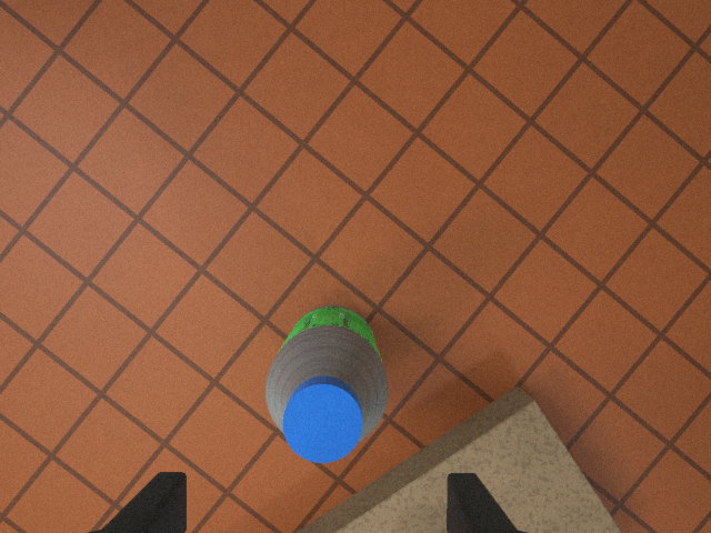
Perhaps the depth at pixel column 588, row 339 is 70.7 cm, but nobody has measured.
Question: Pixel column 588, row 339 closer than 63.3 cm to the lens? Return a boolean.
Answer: True

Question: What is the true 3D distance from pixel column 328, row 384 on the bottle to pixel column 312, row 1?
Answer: About 25.6 cm apart.

